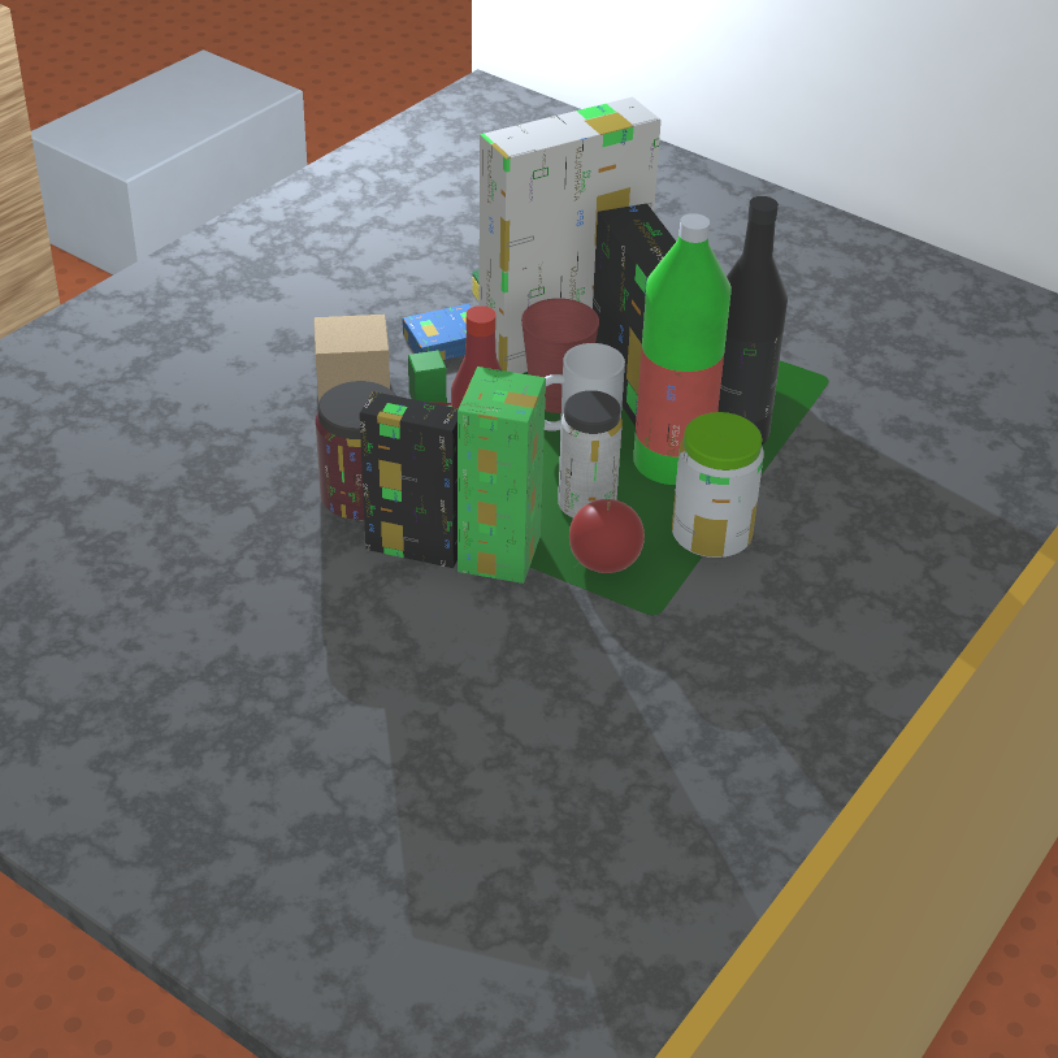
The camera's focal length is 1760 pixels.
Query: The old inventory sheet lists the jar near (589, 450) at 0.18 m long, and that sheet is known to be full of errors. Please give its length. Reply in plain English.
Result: About 0.12 m.
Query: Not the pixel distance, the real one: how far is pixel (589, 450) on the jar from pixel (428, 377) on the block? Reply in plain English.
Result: roughly 0.27 m
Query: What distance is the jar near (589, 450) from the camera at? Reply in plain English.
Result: 1.81 m from the camera.
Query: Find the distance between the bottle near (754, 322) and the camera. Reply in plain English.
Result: 1.88 m or so.
